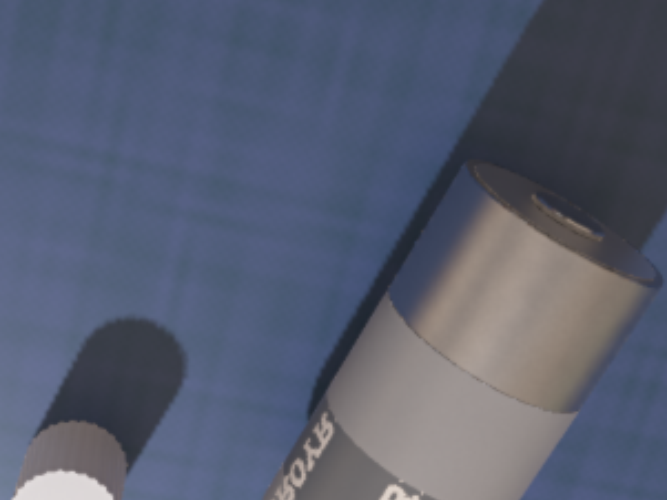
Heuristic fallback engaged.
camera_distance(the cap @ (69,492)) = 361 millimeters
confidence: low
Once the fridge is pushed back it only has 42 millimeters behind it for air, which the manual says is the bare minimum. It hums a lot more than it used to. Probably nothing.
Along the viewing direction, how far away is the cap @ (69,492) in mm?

204

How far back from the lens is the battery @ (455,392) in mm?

184

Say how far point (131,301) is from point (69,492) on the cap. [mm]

30

